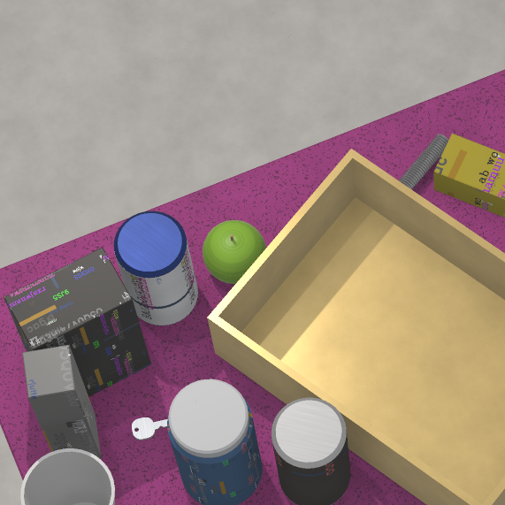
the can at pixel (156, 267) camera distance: 2.21 meters
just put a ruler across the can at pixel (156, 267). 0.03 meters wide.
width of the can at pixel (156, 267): 0.03 meters
